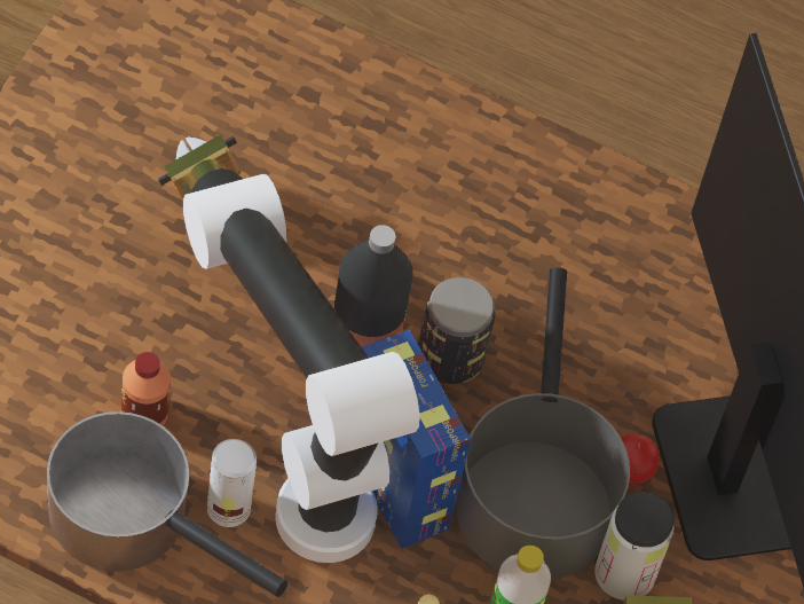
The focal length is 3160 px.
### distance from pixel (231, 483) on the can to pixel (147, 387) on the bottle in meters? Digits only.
0.17

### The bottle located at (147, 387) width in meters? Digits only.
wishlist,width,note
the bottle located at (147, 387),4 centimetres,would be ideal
0.06

